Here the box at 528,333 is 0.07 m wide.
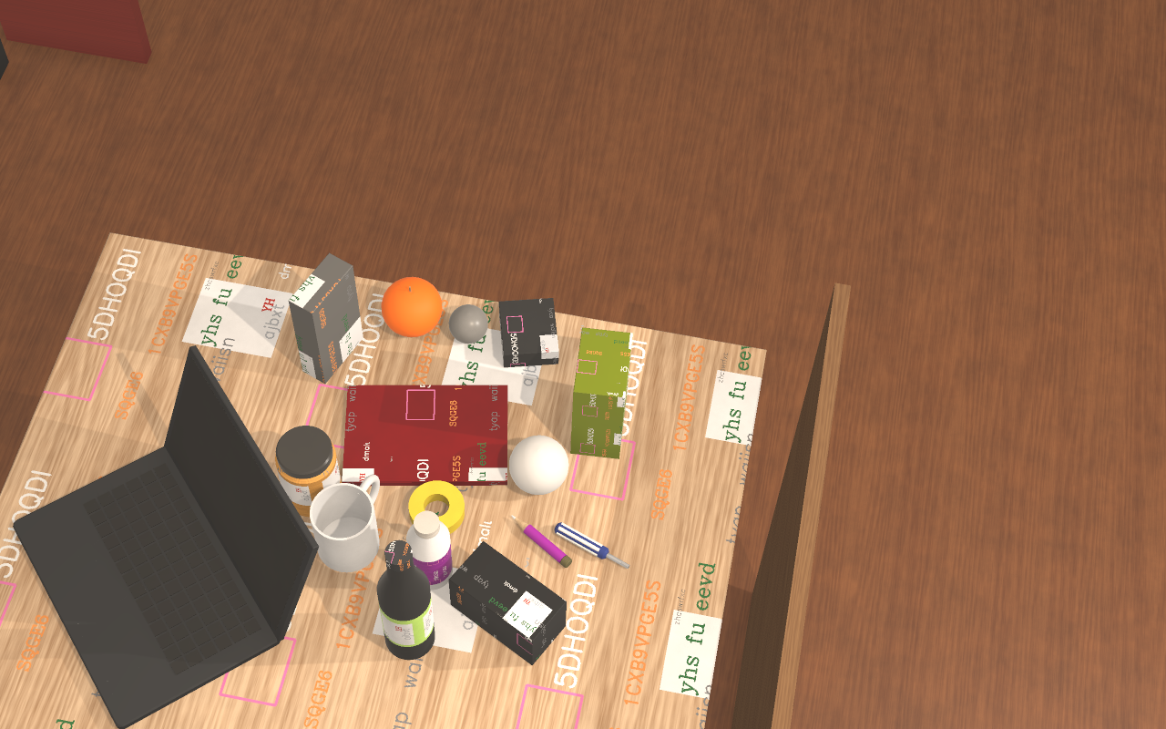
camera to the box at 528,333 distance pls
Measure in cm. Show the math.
Physical size ≈ 7.0 cm (given)
Edges: (501, 334), (556, 330)
Size in the image = sqrt((556 - 501)^2 + (334 - 330)^2) = 55 px
Focal length ≈ 1750 px
Depth = focal length * physical size / size in the image = 1750 * 7.0 / 55 = 222.7 cm
